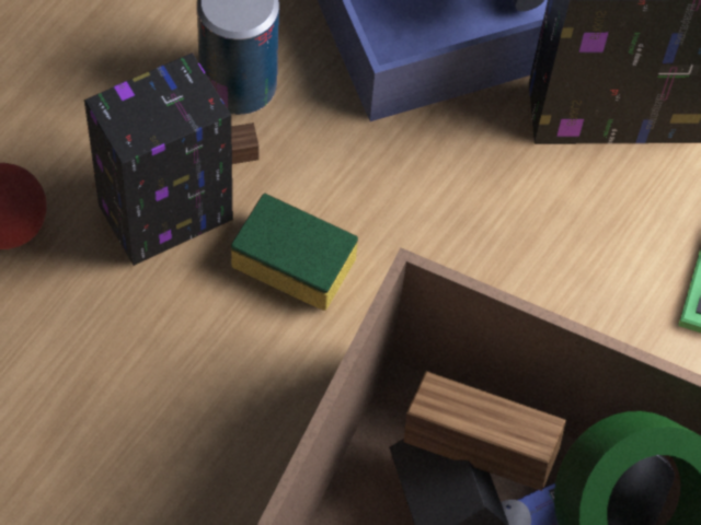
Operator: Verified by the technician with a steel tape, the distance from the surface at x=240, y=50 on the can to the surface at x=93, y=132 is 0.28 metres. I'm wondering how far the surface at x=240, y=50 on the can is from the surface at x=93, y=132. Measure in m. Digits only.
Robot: 0.28
